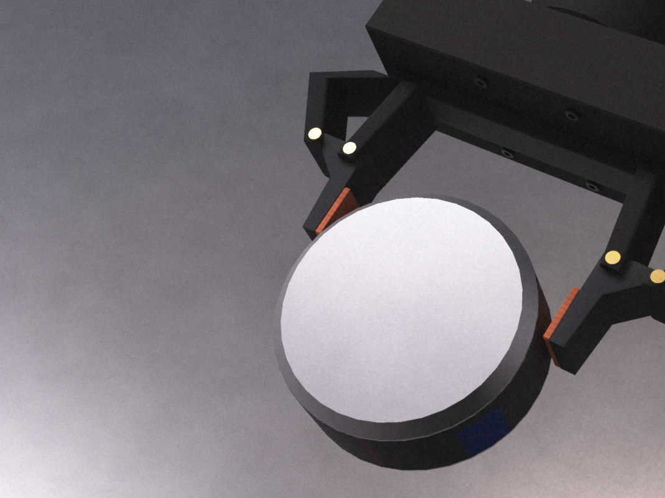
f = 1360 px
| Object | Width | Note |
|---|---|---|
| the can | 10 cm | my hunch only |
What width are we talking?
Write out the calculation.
Depth ≈ 41.7 cm
Opposite edges: (286, 384), (539, 283)
Span in pixels = √((539 - 286)² + (384 - 283)²) = 272 px
True span = depth · span in pixels / focal length = 41.7 · 272 / 1360 = 8.3 cm
